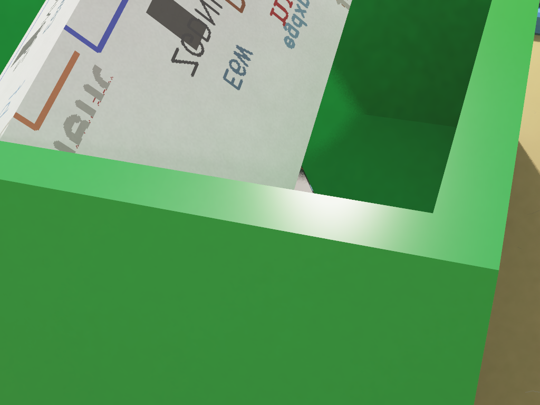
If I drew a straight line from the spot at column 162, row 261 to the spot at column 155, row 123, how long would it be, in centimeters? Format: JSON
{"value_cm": 6.3}
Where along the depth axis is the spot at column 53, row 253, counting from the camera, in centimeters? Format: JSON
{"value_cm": 15.1}
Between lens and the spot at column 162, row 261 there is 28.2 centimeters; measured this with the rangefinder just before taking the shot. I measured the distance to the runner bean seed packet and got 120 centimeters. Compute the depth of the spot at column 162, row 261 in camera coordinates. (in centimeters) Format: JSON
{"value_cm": 28.2}
